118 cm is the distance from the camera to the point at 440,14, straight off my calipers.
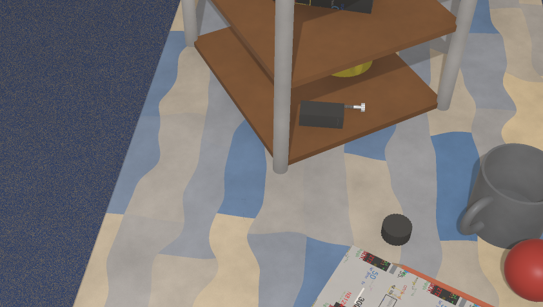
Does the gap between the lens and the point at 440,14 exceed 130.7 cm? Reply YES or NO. NO
